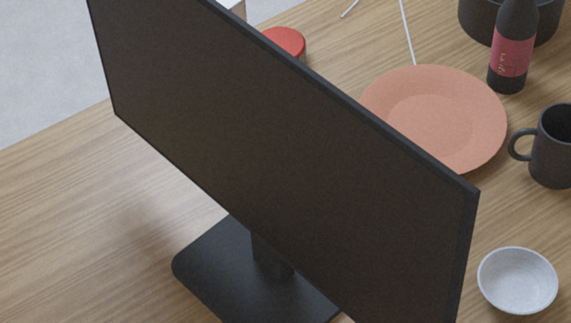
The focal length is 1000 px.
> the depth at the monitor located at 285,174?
That's 109.8 cm.
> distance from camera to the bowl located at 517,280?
I'd estimate 132.9 cm.
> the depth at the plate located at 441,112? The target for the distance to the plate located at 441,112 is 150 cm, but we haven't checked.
The plate located at 441,112 sits about 152 cm away.
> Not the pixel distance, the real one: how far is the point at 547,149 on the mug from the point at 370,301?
It's about 40.5 cm.
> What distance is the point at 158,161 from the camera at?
I'd estimate 148.4 cm.
